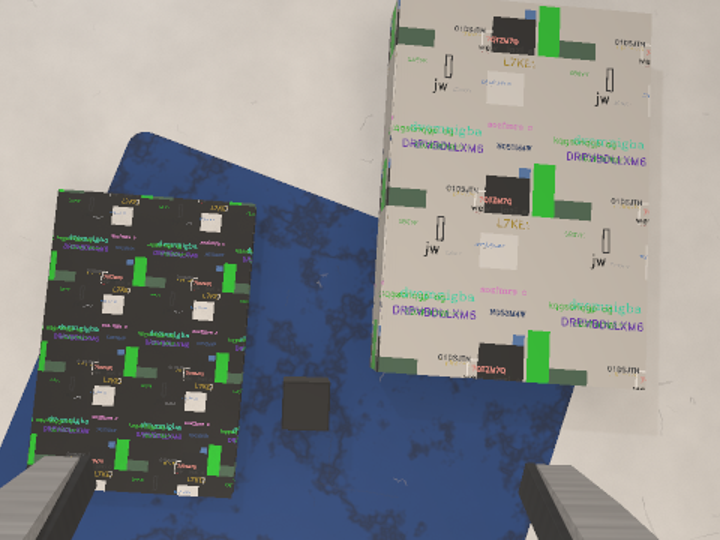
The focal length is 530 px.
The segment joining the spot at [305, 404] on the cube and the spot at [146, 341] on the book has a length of 0.105 m.
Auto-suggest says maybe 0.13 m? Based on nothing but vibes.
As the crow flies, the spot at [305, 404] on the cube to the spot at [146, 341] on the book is 0.105 m.
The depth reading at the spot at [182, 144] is 0.334 m.
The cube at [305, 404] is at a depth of 0.303 m.
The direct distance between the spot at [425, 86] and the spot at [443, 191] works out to 0.066 m.
